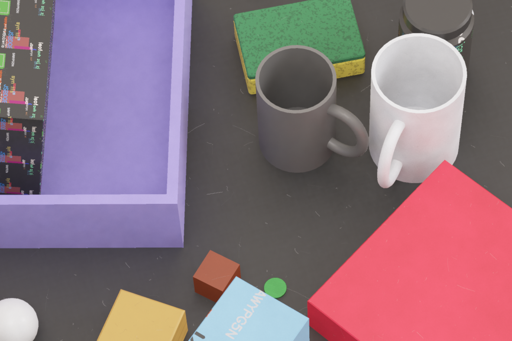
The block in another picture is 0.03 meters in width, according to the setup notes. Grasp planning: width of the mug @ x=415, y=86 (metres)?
Around 0.08 meters across.
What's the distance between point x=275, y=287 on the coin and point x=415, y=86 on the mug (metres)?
approx 0.21 meters
